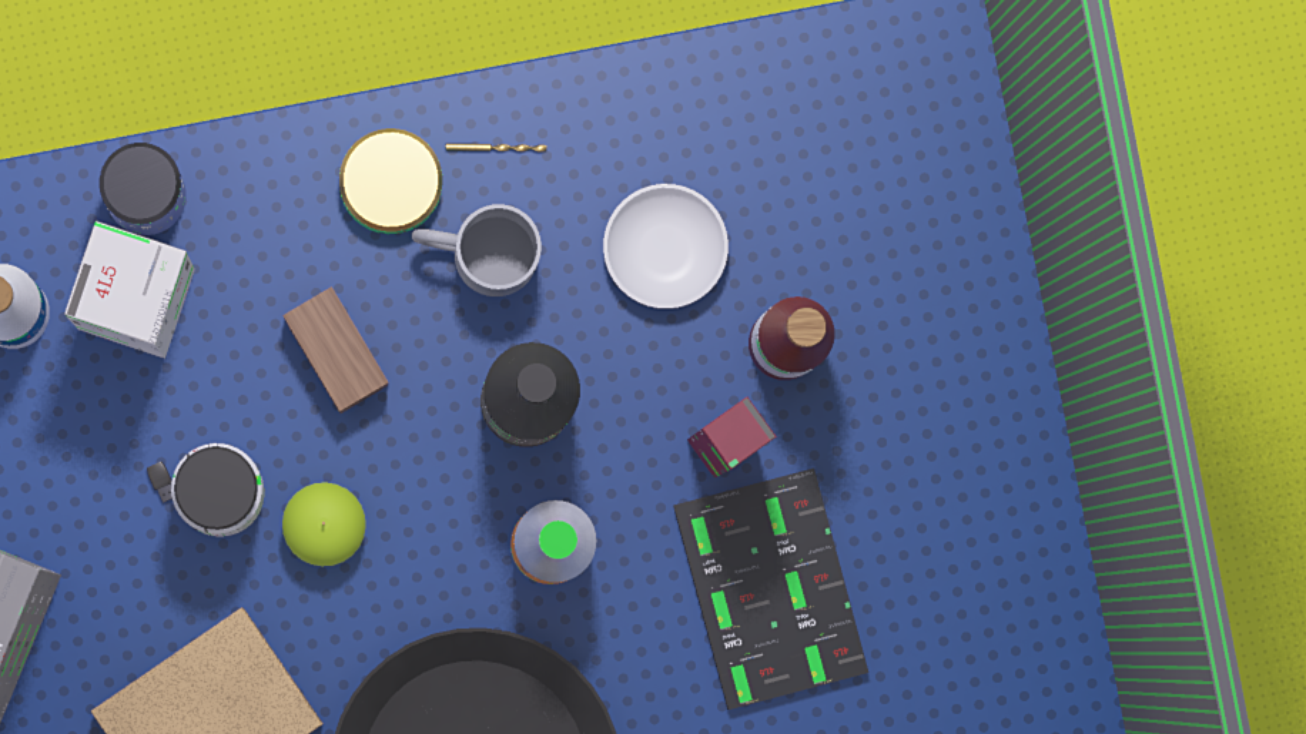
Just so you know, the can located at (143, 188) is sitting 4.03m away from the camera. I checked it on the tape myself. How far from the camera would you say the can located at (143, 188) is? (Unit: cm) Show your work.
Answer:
Distance from the camera ≈ 403.0 cm (as stated)
There's nothing to calculate: the depth is 403.0 cm.
